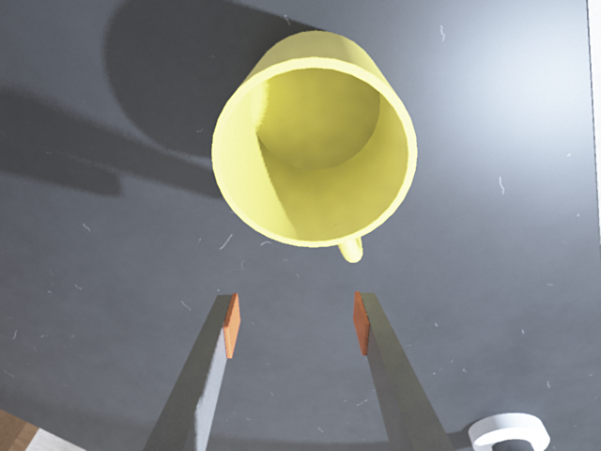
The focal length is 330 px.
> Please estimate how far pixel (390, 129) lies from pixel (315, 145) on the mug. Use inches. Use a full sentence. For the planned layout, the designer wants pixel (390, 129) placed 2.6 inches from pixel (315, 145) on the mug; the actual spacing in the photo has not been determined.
The distance from pixel (315, 145) on the mug to pixel (390, 129) is 2.3 inches.
